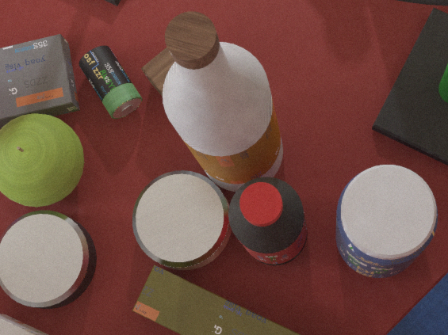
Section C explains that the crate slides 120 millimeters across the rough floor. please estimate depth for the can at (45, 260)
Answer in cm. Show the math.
Physical span ~ 8.9 cm
Opposite edges: (0, 238), (90, 283)
Span in pixels = sqrt((90 - 0)**2 + (283 - 238)**2) = 101 px
Focal length ~ 870 px
Depth = focal length * physical span / span in pixels = 870 * 8.9 / 101 = 76.7 cm
